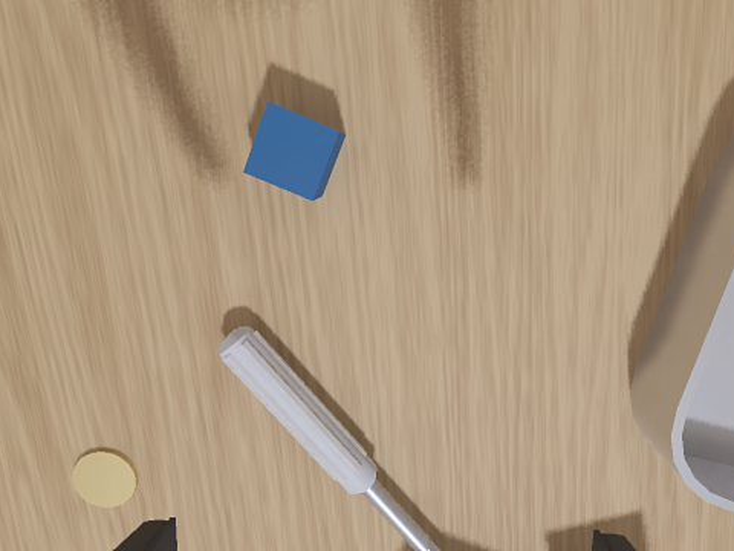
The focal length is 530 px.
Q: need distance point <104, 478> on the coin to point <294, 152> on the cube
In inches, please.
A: ~6 in
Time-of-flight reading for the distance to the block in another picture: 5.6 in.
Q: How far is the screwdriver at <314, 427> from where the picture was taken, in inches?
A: ~7.7 in
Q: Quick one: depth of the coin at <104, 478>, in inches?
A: ~8.6 in
